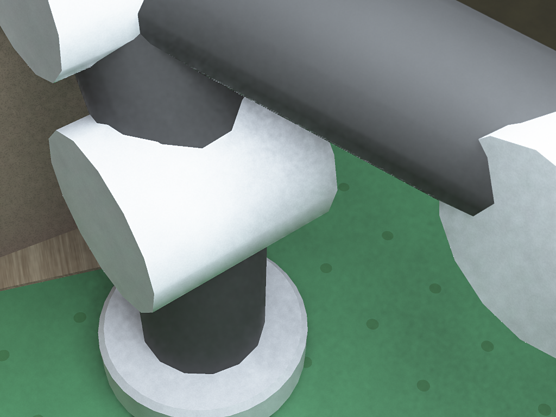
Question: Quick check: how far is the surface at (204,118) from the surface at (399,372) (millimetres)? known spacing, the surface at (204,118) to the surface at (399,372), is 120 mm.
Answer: 120 millimetres

